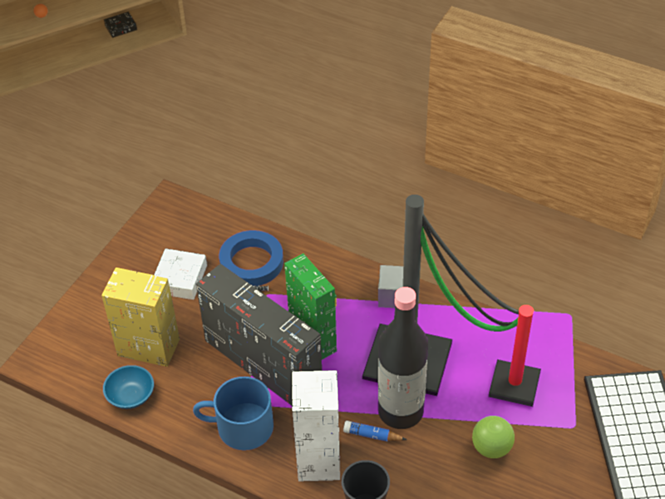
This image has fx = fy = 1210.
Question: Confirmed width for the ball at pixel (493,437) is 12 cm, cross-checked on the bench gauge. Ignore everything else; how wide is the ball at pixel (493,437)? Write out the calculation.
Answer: Physical size = 12.0 cm (given)
No estimate is needed, so the answer is 12.0 cm.
